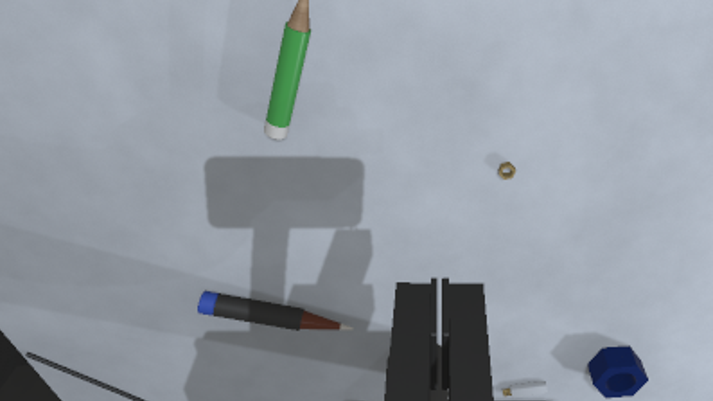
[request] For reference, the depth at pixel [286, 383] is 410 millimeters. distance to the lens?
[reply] 410 millimeters
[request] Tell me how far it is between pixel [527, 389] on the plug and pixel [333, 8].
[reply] 290 millimeters
